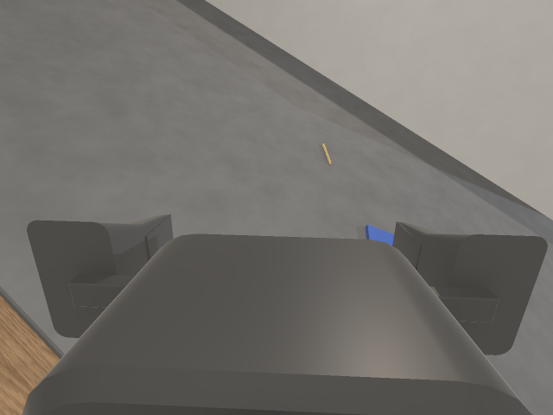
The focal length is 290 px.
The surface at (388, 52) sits 36 in from the camera.
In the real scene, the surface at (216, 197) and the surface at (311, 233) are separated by 6 in, point to point.
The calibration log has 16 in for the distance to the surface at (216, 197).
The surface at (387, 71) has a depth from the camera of 36 in.
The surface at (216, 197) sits 16 in from the camera.
